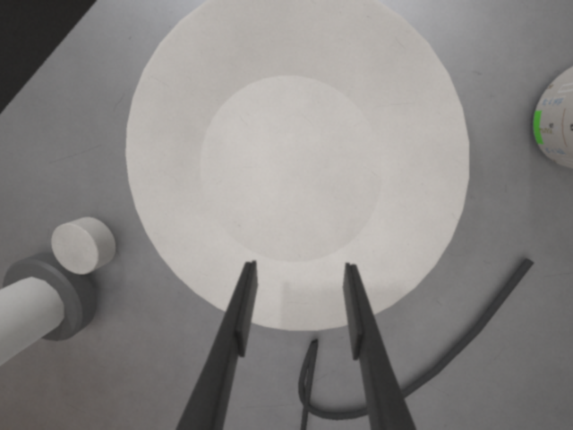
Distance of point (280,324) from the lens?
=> The camera is 0.26 m from point (280,324).
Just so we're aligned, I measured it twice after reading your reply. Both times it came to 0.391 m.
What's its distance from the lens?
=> 0.391 m, as you mentioned.
